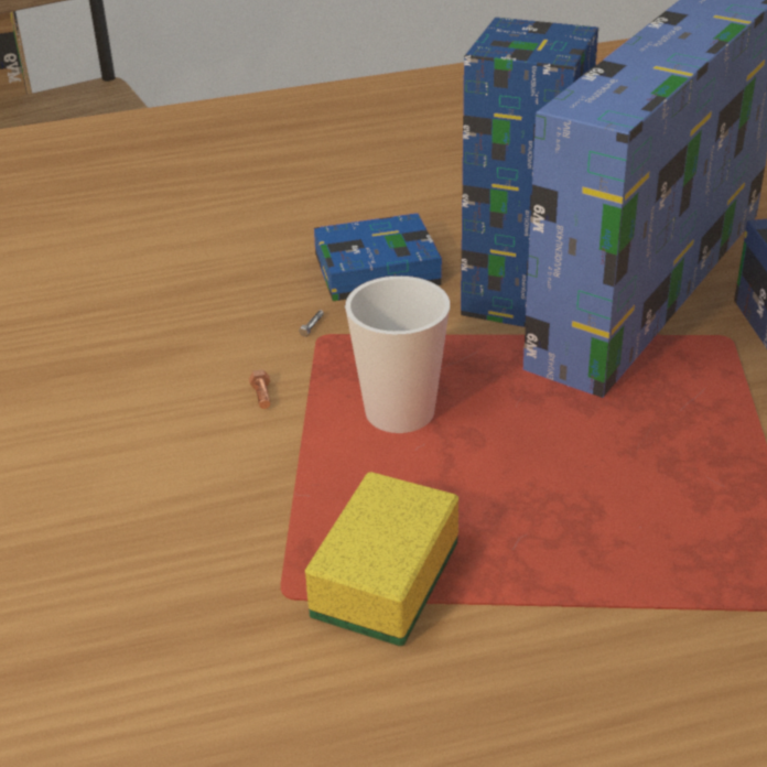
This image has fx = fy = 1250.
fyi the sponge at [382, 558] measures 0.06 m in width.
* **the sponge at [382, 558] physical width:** 0.06 m.
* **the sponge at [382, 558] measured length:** 0.085 m.
